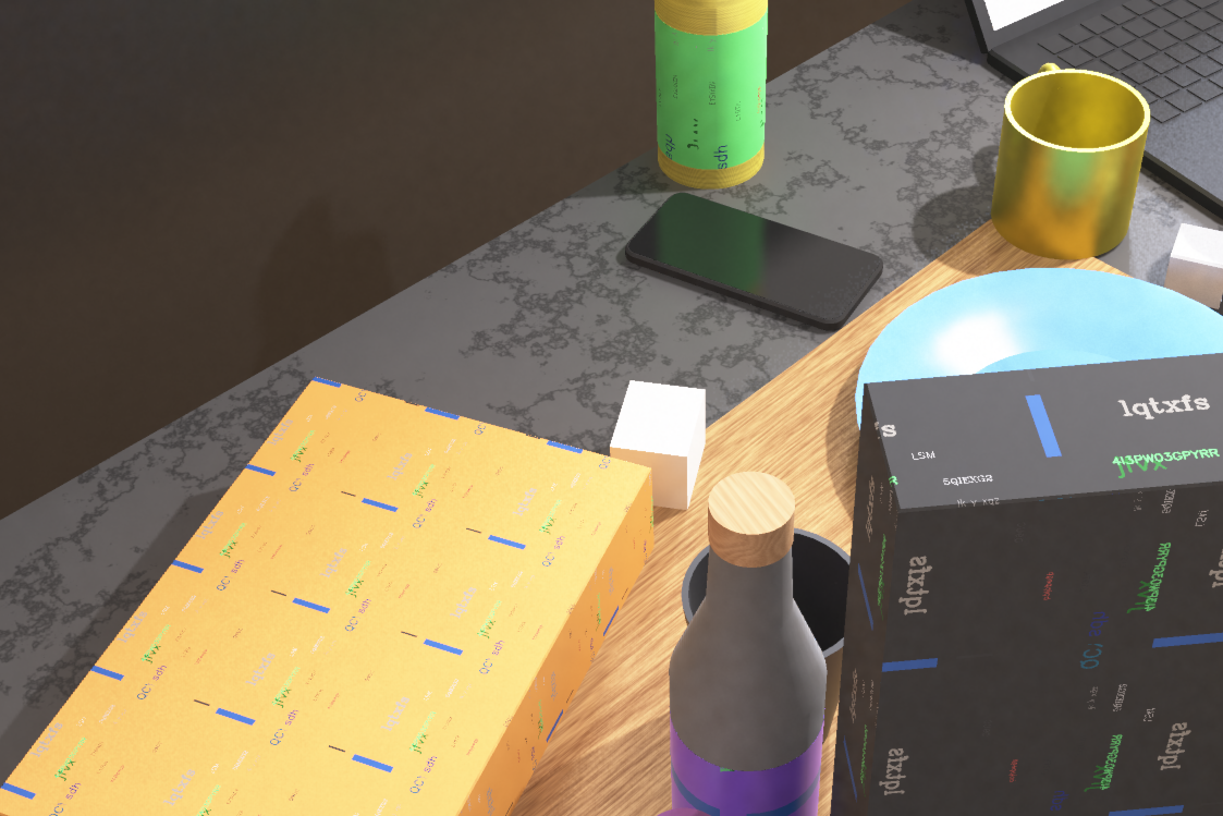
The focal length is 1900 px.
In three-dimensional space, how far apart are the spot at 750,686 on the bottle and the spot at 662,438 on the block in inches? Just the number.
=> 10.9
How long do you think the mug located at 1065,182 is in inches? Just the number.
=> 4.4
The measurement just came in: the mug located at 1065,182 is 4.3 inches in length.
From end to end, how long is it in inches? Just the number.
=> 4.3
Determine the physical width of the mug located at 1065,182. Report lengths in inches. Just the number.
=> 3
